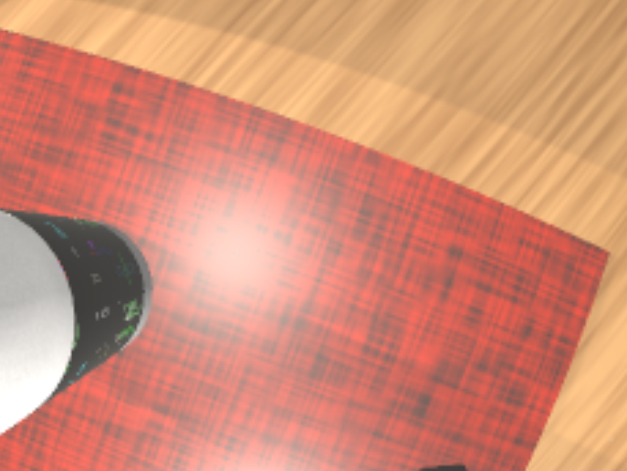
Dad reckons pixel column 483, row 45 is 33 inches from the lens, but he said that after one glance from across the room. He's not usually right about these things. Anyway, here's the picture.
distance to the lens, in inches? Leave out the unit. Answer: 8.9
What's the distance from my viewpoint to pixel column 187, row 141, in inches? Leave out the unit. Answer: 8.5
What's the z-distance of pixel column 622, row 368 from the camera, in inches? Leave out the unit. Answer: 8.9
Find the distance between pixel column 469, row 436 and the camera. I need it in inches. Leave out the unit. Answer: 8.7
